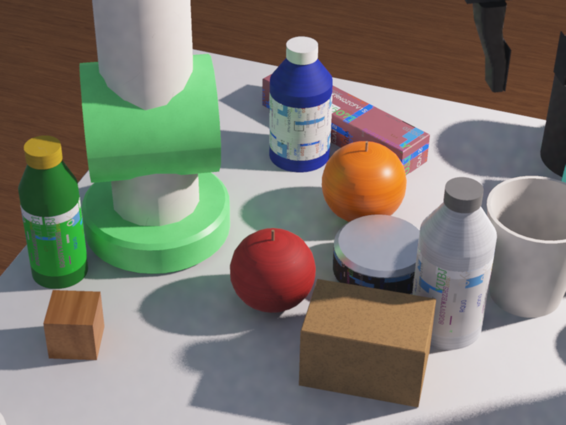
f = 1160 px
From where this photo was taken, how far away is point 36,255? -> 39.6 inches
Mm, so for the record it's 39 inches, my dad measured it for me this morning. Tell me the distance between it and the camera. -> 39 inches
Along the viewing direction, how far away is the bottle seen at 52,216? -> 37.8 inches
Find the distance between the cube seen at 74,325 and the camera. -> 36.2 inches
